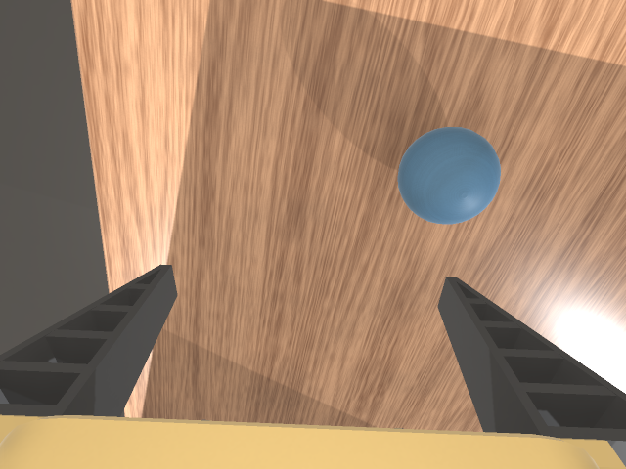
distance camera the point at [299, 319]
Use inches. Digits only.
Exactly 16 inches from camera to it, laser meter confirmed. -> 16
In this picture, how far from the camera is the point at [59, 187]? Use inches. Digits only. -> 50.4
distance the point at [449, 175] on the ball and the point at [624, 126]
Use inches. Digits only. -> 7.2
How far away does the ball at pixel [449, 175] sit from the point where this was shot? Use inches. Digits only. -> 9.6
